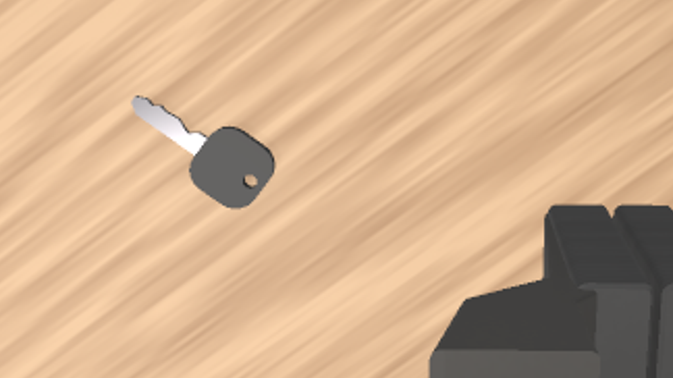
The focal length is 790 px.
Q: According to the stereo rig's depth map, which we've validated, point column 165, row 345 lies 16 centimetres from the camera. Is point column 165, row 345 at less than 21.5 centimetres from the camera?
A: yes
